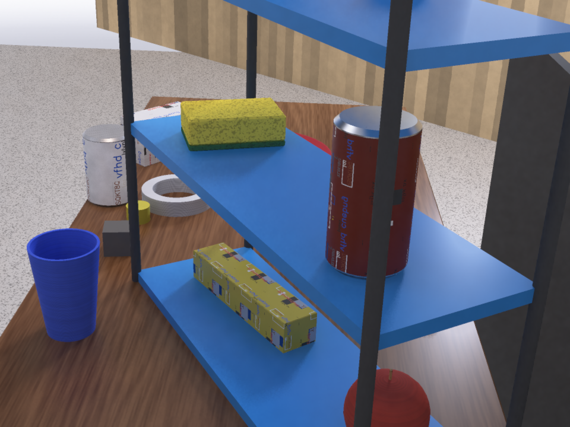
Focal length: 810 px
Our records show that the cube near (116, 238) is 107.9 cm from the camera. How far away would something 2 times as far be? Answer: 215.8 cm
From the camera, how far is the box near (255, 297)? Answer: 90.8 cm
